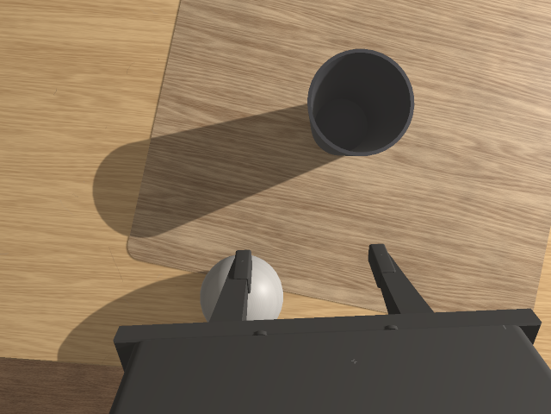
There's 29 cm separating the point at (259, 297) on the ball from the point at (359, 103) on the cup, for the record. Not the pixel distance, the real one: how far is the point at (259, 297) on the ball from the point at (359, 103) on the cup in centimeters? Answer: 29 centimeters
